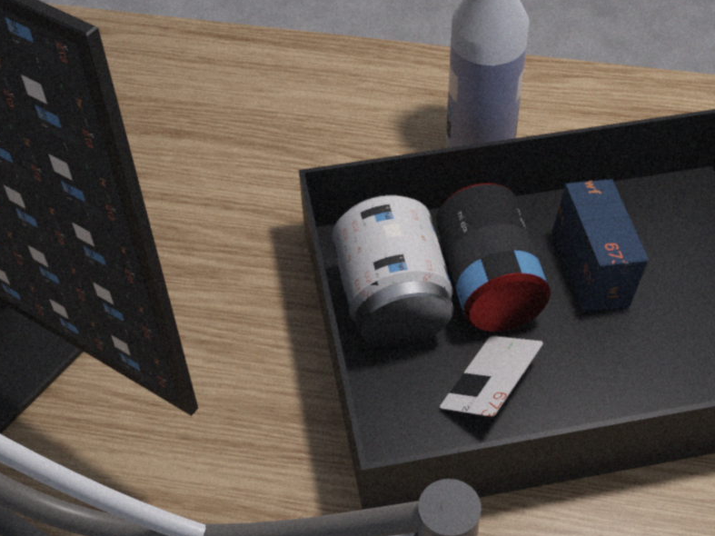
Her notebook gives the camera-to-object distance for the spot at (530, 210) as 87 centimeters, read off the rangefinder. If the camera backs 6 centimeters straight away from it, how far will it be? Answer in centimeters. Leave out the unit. 93
